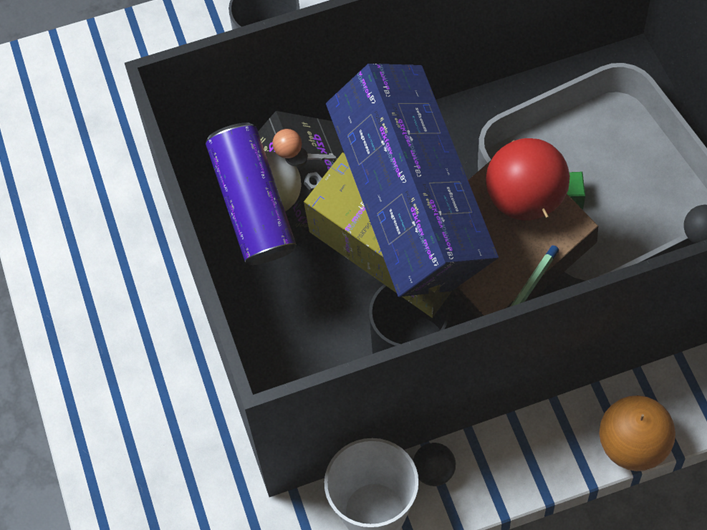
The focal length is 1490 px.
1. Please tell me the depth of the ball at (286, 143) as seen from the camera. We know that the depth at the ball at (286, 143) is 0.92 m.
0.92 m
